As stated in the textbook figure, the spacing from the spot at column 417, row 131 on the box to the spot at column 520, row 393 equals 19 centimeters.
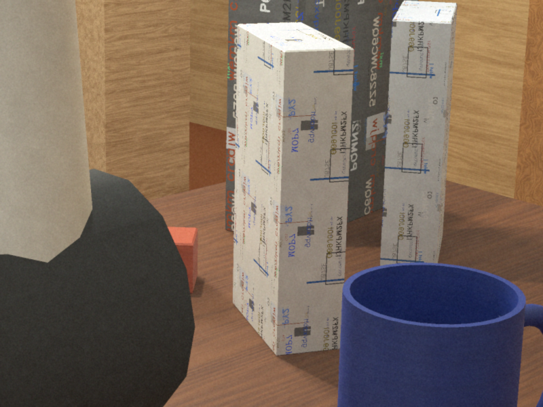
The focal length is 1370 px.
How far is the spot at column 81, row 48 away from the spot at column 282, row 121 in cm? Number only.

248

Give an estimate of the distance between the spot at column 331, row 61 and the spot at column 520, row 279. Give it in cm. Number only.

22

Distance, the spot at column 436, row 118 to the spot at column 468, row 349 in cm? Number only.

31

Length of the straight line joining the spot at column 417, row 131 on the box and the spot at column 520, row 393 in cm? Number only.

19

